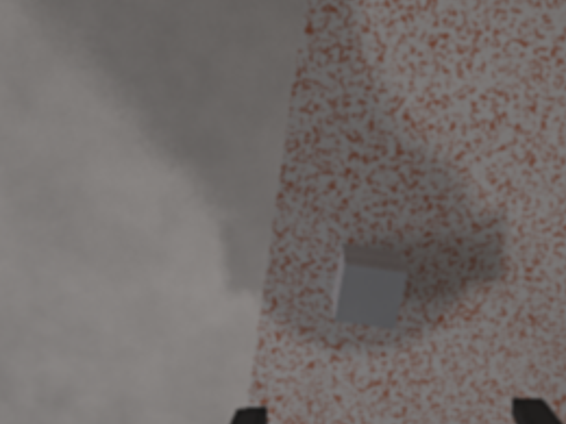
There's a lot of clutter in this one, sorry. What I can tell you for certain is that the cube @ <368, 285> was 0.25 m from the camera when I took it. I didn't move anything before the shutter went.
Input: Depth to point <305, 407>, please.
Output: 0.3 m
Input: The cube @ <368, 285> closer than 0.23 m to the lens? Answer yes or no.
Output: no
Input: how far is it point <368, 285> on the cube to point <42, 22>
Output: 0.18 m
